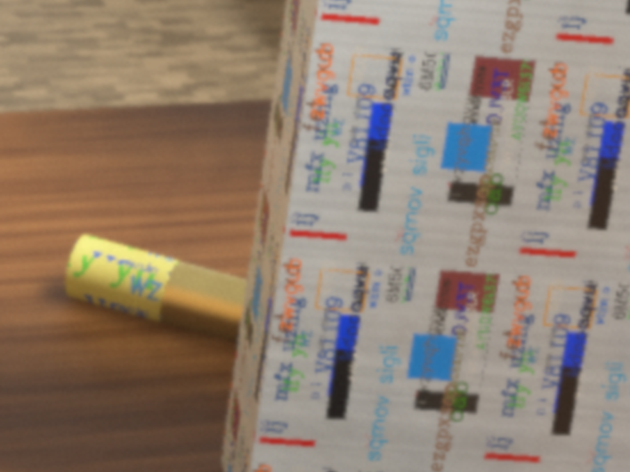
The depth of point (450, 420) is 47.2 inches.
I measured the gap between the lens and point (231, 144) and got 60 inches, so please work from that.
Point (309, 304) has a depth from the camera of 48.8 inches.
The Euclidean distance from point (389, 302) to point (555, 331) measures 1.9 inches.
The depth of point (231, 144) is 60 inches.
